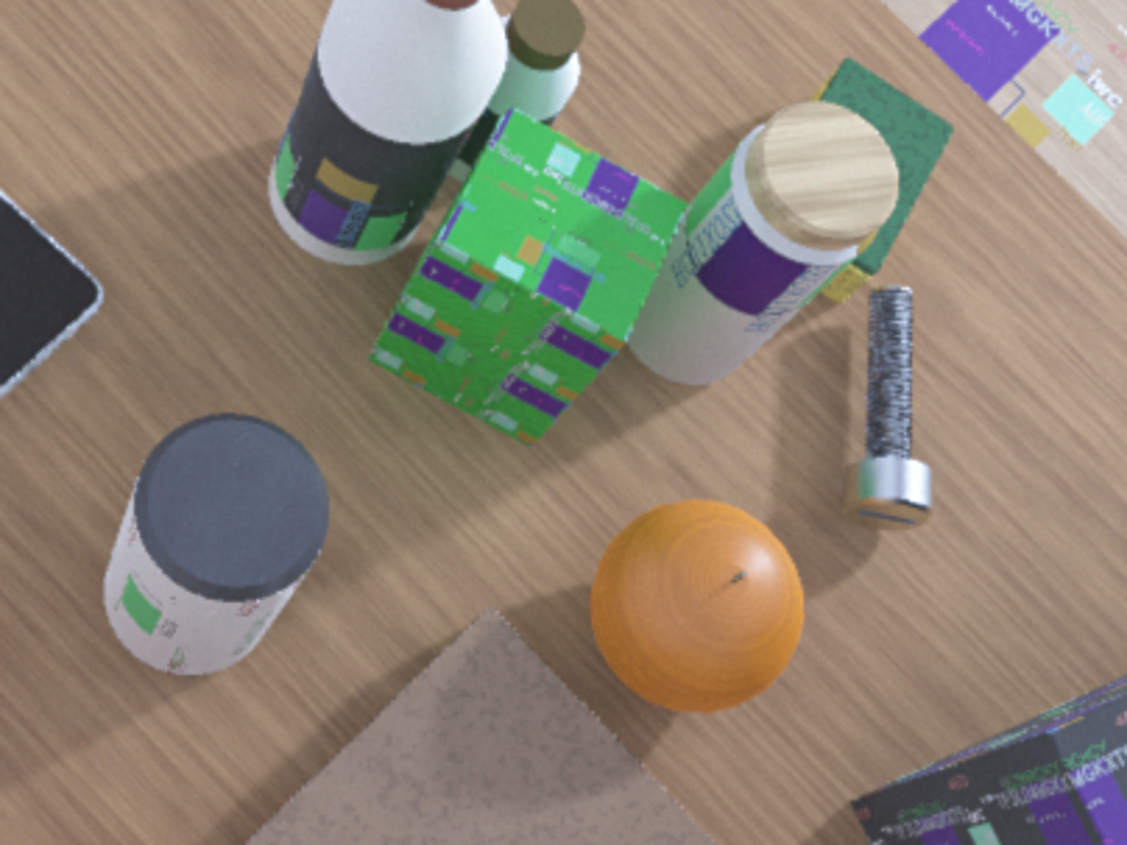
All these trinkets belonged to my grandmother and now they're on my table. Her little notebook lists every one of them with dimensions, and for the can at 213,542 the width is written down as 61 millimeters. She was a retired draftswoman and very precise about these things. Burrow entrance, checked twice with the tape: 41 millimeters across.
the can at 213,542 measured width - 61 millimeters
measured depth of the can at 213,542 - 631 millimeters
